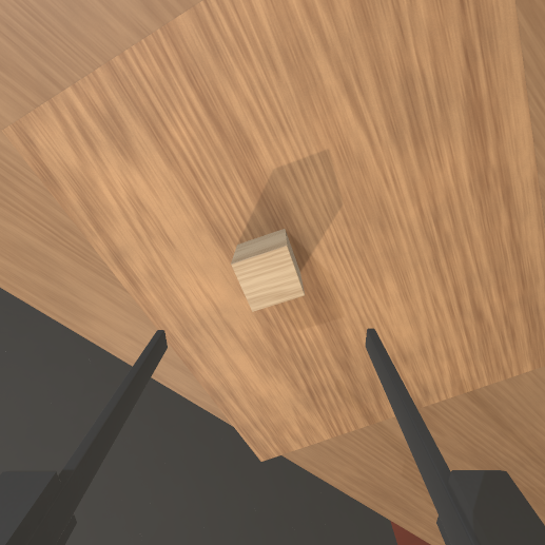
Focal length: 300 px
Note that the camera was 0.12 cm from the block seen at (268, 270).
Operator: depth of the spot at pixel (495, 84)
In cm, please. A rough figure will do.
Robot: 21 cm.
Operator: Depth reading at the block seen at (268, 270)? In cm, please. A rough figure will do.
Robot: I think there's been a mix-up: it looks like 22 cm, not 0.12 cm.
